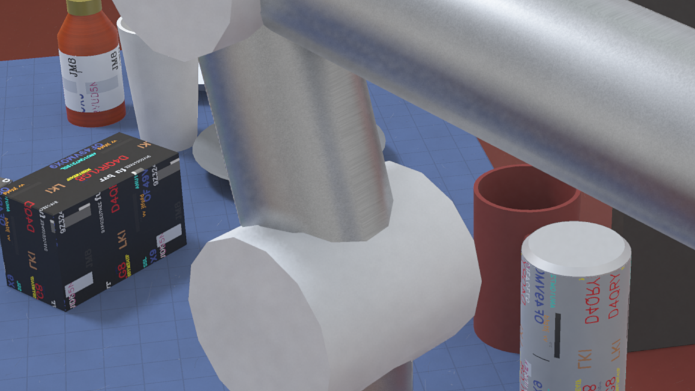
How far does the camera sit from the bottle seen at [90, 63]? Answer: 143.7 centimeters.
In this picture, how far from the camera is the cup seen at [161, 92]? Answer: 138 centimeters.
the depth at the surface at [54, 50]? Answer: 393 centimeters.
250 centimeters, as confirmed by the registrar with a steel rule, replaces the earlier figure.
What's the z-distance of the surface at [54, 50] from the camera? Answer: 250 centimeters.
